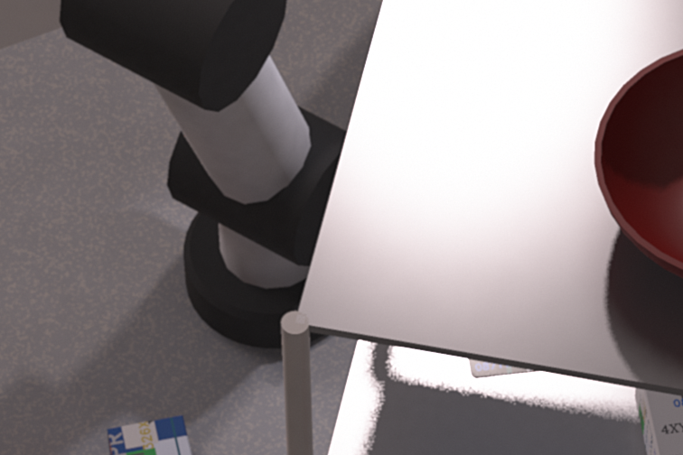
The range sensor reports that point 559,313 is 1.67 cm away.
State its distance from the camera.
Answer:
Roughly 1.67 metres. The 1.67 cm figure must have the wrong number or unit.
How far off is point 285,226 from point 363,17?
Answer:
0.29 metres.
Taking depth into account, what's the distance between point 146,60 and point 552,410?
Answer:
0.32 metres.
